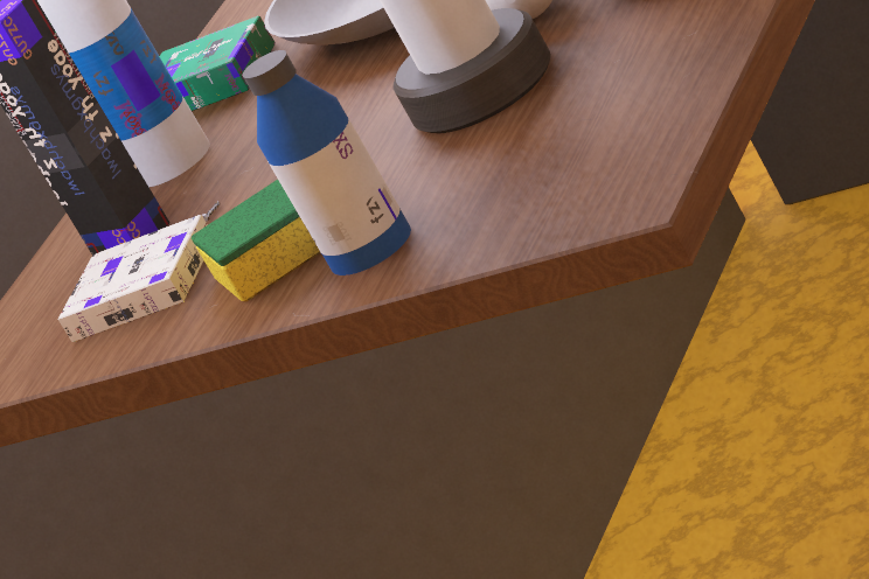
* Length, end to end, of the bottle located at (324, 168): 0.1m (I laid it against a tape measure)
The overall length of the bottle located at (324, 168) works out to 0.1m.
